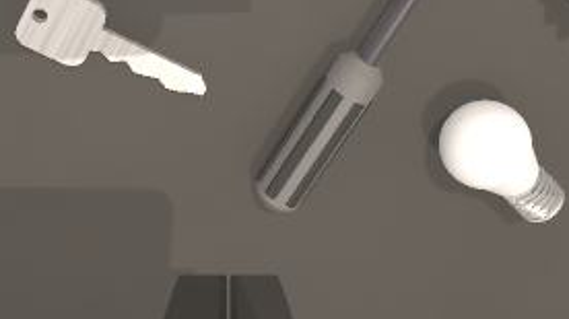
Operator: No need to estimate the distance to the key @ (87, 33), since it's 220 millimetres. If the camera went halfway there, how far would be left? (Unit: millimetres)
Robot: 110 millimetres
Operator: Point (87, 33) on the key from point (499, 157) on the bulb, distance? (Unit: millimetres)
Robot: 115 millimetres
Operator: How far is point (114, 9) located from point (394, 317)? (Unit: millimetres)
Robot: 144 millimetres
